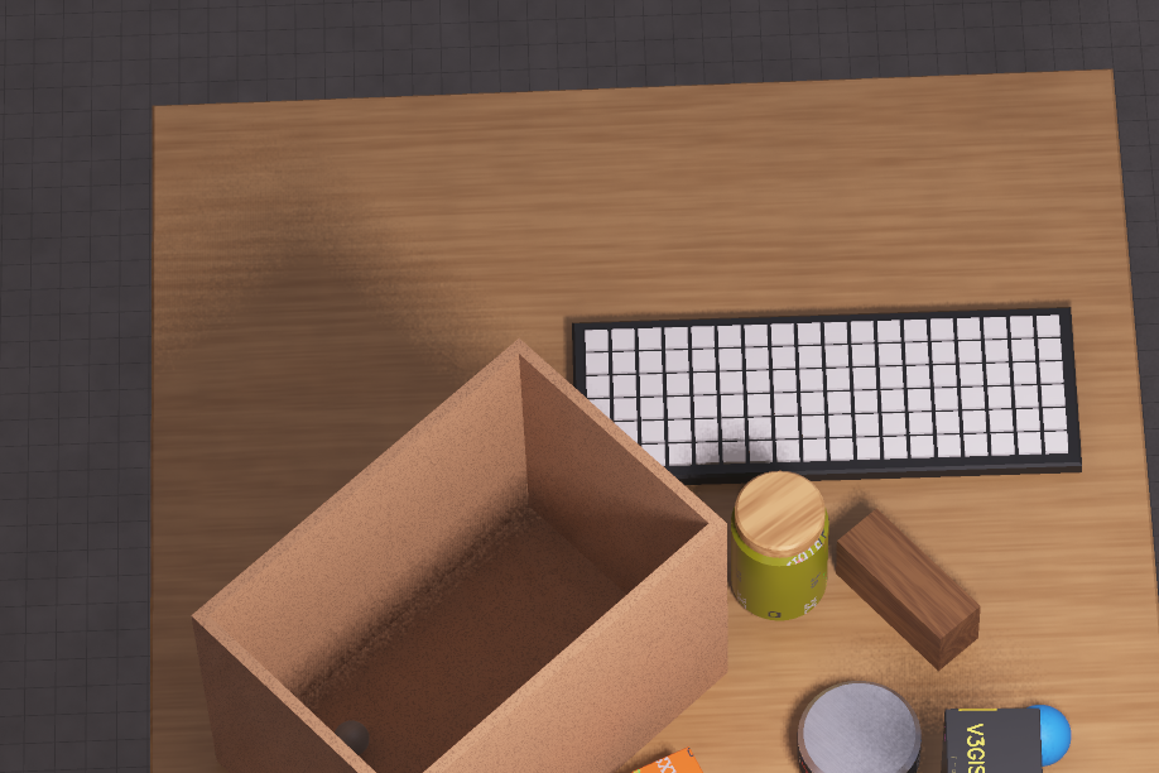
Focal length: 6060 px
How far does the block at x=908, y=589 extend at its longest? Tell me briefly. 11 cm or so.
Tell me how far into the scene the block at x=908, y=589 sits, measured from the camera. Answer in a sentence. It's about 419 cm away.
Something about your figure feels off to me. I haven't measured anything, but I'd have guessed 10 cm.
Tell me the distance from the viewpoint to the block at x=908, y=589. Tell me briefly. About 419 cm.
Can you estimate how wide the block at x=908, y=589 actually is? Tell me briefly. 5 cm or so.
